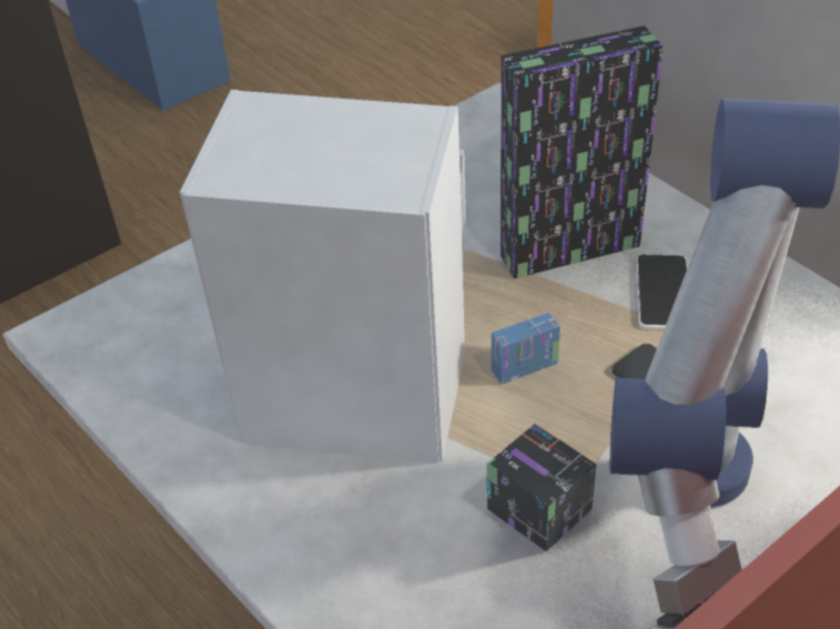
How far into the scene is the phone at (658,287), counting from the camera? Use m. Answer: 1.59m.
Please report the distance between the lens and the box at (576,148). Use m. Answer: 1.49m.
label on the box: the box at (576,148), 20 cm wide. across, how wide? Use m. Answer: 0.2m.
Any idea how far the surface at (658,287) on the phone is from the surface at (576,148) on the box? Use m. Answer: 0.22m.
